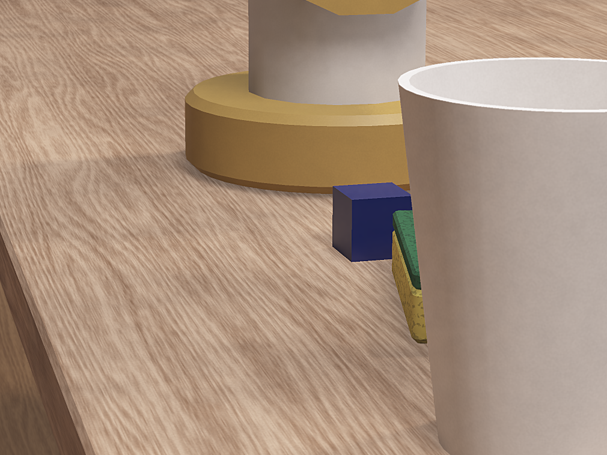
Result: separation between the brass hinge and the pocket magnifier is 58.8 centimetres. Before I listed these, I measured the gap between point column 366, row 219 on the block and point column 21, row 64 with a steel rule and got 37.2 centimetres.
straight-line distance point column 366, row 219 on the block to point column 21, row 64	37.2 centimetres.
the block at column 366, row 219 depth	51.6 centimetres.
